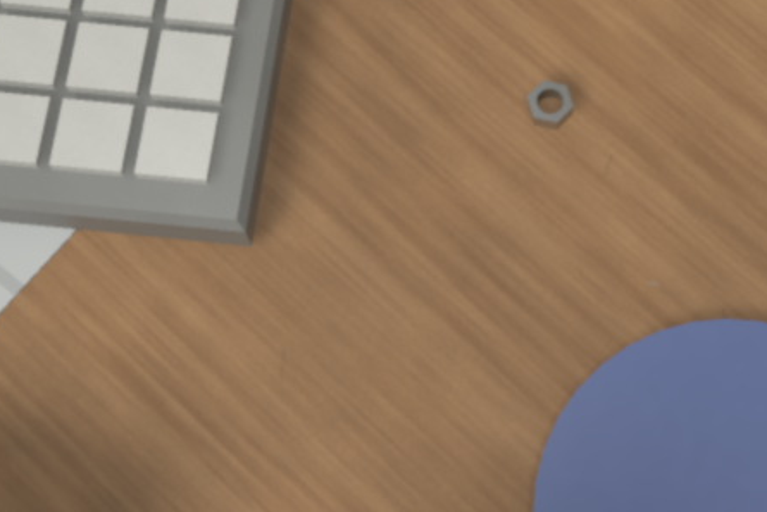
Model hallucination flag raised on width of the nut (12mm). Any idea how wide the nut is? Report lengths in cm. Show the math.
Distance from the camera ≈ 40.4 cm
Endpoints: (528, 105), (573, 105)
Size in the image = 573 − 528 = 45 px
Focal length ≈ 1740 px
Real size = distance from the camera × size in the image ÷ focal length = 40.4 × 45 ÷ 1740 = 1.0 cm
